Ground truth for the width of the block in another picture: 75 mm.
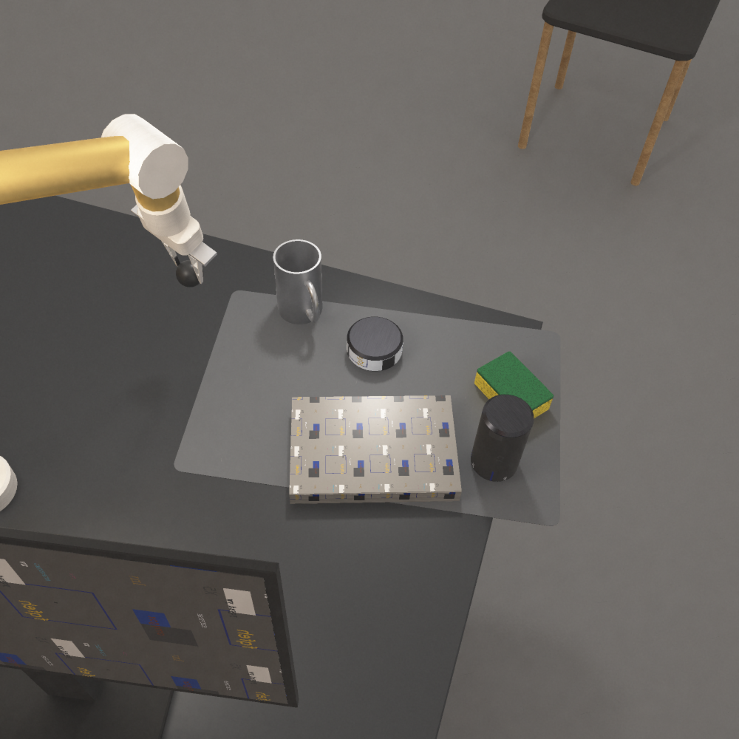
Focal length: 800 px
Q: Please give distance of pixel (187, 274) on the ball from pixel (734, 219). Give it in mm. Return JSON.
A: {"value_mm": 1944}
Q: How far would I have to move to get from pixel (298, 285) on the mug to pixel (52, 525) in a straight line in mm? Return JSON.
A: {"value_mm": 472}
